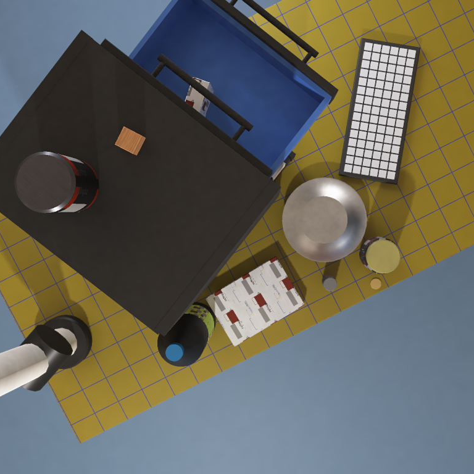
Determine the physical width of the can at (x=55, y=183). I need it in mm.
70 mm or so.
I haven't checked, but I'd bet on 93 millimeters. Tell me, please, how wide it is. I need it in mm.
Looks like 70 mm.
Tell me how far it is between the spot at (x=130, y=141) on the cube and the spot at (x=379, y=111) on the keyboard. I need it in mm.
Estimated: 703 mm.
